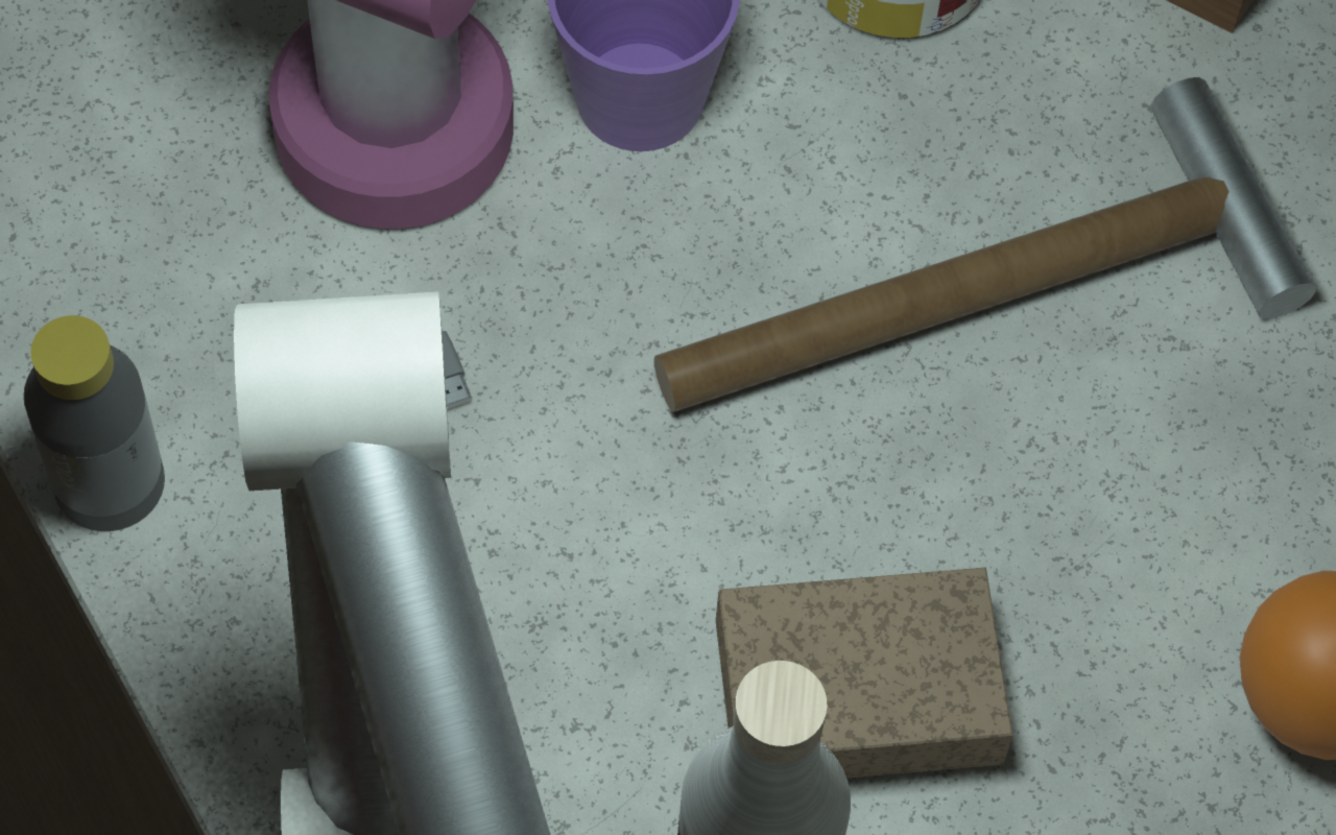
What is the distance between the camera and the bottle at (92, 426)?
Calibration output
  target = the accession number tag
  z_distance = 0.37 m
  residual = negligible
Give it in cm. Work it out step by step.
Physical span: about 4.5 cm
Edge pixels: (37, 441), (147, 404)
Apparent span = sqrt((147 - 37)^2 + (441 - 404)^2) = 116 px
Focal length: about 3240 px
Distance = focal length * physical span / apparent span = 3240 * 4.5 / 116 = 125.7 cm
